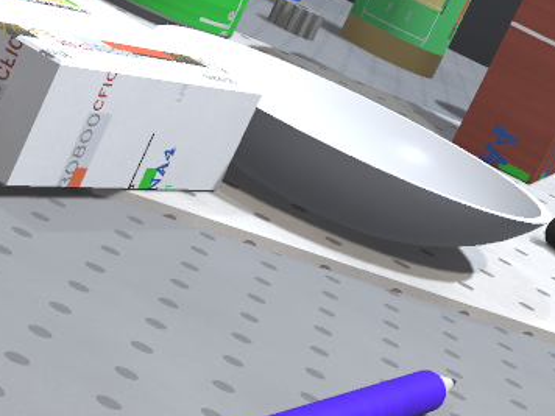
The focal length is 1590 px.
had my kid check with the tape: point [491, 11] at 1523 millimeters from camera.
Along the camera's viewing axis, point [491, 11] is 1523 millimeters out.
